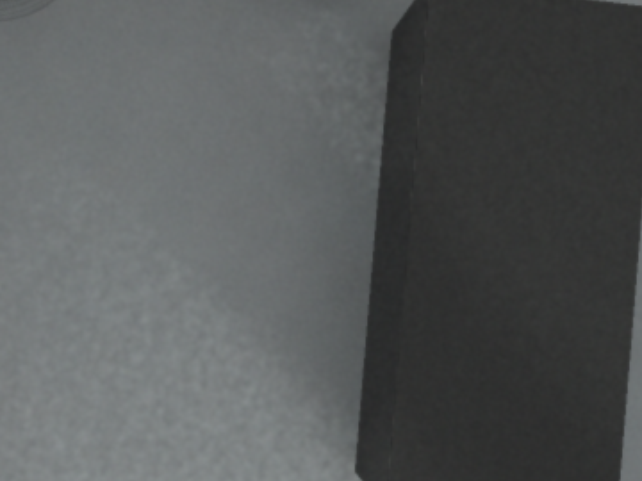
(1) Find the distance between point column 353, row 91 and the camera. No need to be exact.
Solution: 22 centimetres.
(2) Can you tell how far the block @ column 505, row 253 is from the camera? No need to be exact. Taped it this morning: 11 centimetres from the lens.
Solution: 11 centimetres.
